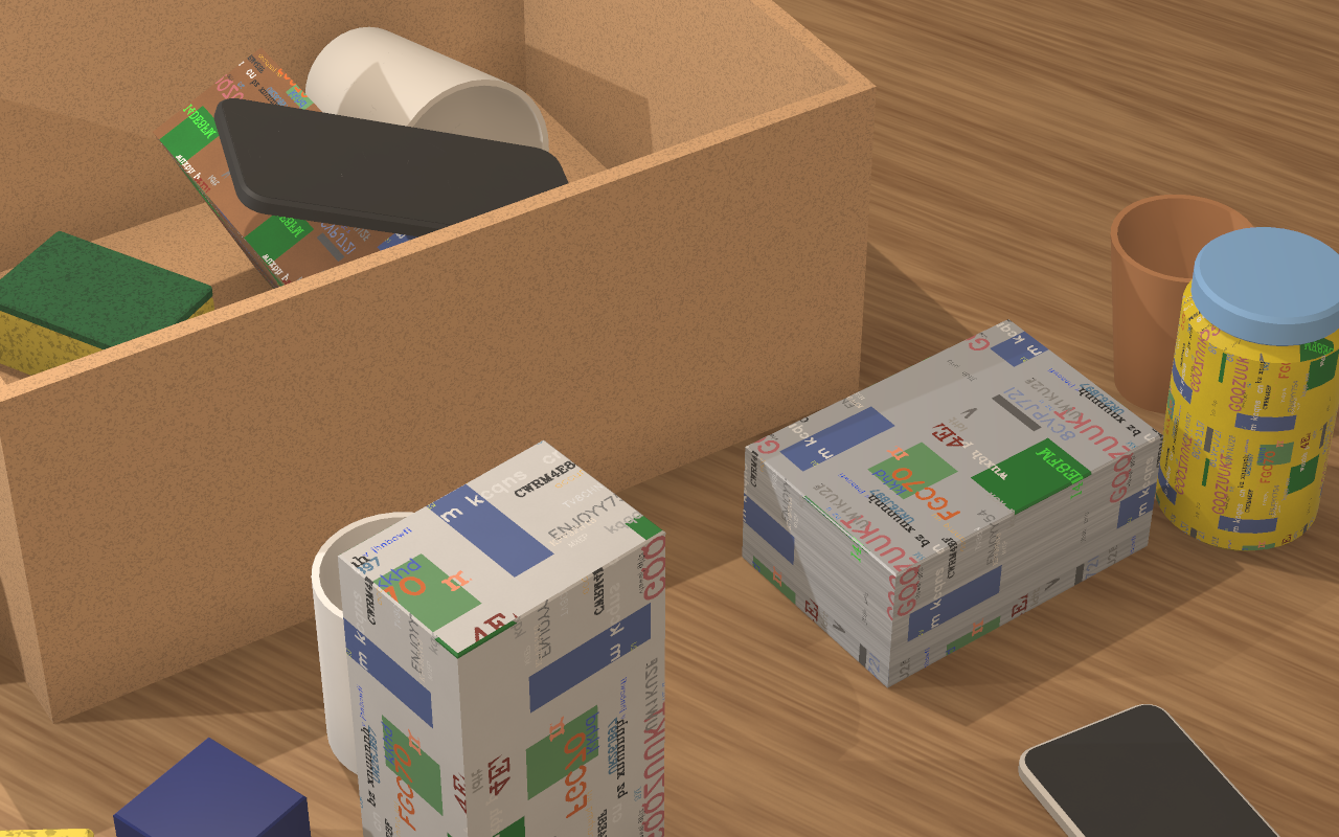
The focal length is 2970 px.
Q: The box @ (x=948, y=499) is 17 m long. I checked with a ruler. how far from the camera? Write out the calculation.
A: 17 m can't be right, so I'll go by the picture.
Actual size ≈ 16.6 cm
Endpoints: (777, 588), (1118, 402)
Apparent size = √((1118 − 777)² + (588 − 402)²) = 388 px
Depth = focal length × actual size ÷ apparent size = 2970 × 16.6 ÷ 388 = 127.1 cm
